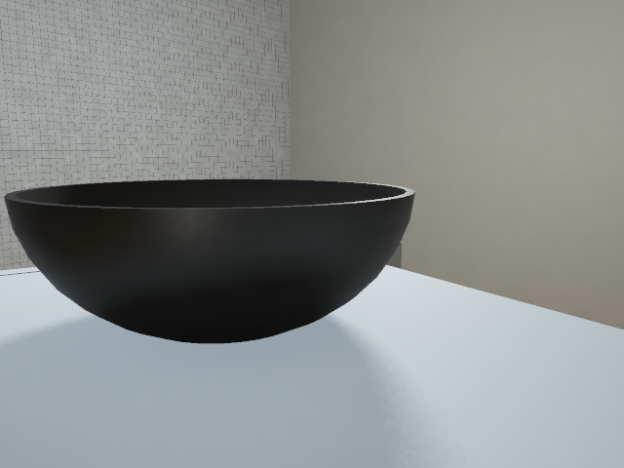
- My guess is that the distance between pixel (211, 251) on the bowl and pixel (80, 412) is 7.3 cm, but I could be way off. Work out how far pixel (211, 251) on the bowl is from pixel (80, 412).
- 5 cm
